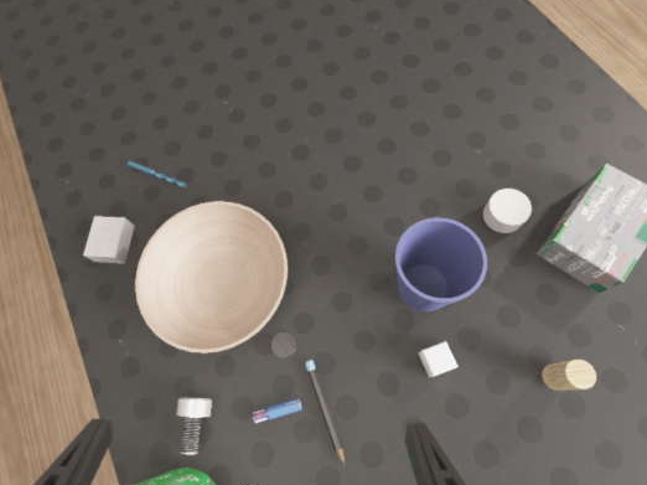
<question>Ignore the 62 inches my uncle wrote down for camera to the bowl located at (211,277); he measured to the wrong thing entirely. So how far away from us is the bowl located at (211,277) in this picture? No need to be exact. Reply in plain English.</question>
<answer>Seen from the camera, the bowl located at (211,277) lies at a depth of 18 inches.</answer>
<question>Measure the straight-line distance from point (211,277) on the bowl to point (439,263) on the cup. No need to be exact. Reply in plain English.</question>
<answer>The 3D distance between point (211,277) on the bowl and point (439,263) on the cup comes to 9 inches.</answer>
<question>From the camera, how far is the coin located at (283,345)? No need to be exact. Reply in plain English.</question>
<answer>The distance between the lens and the coin located at (283,345) is 17 inches.</answer>
